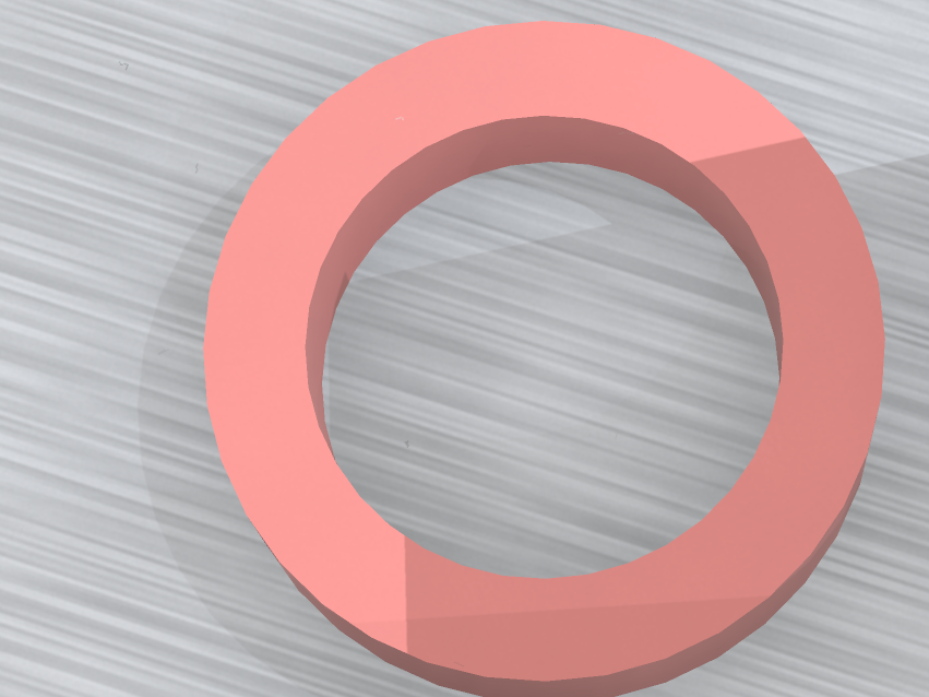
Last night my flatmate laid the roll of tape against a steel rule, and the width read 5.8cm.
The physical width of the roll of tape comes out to 5.8cm.
